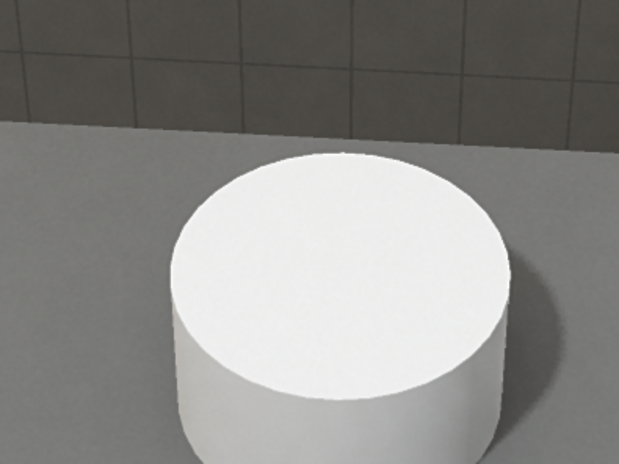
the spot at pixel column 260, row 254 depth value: 31.1 cm.
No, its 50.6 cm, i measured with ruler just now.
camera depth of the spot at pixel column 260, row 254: 50.6 cm.
